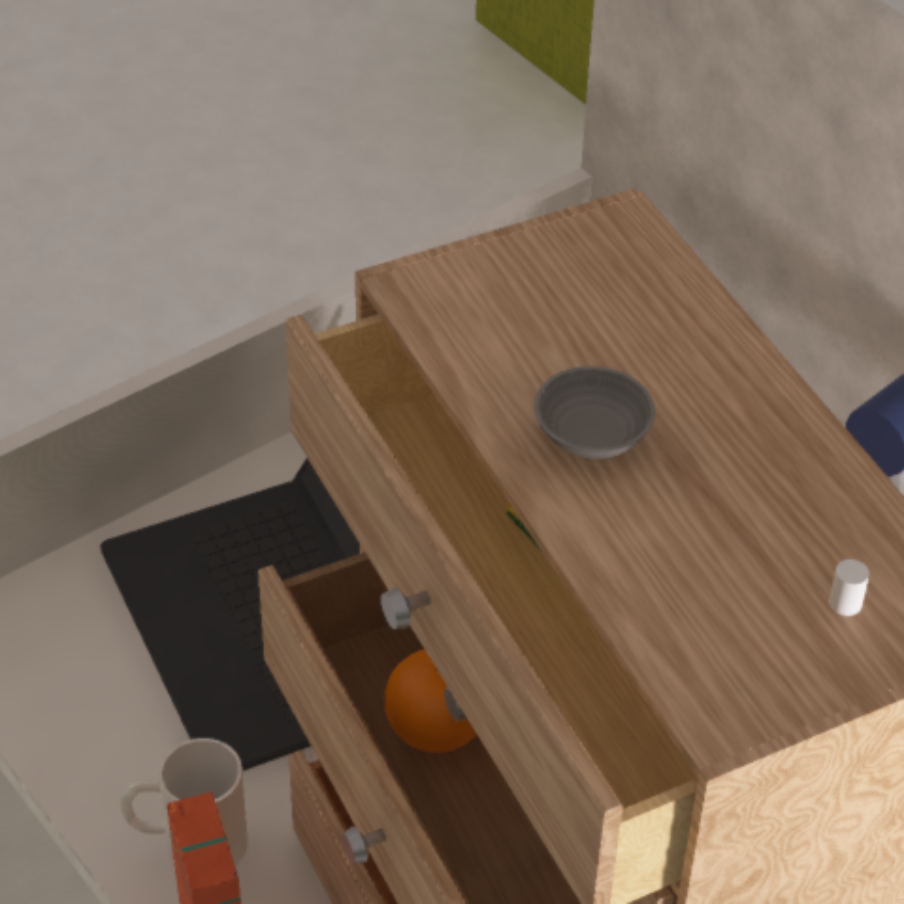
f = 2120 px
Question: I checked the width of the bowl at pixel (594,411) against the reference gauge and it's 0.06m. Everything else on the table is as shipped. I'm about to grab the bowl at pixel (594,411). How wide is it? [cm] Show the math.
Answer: True span = 6.0 cm (your figure)
So the width is 6.0 cm.
